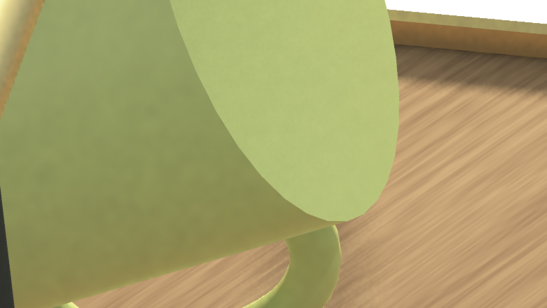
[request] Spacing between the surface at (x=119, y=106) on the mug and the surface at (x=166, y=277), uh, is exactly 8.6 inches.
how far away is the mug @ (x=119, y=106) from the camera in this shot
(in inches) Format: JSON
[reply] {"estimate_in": 17.7}
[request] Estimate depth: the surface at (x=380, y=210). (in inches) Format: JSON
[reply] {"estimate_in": 26.8}
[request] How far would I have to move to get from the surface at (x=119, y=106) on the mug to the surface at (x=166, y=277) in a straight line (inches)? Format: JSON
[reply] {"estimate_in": 8.6}
